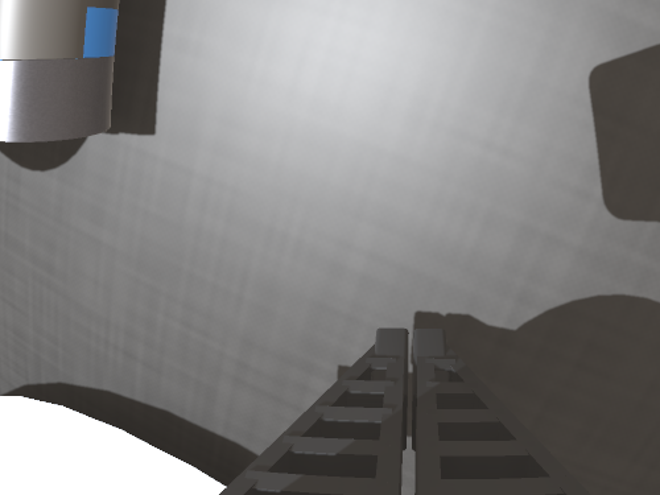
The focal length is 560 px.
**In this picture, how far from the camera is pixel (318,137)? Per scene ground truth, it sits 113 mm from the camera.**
113 mm

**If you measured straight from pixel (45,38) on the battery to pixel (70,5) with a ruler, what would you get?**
8 mm

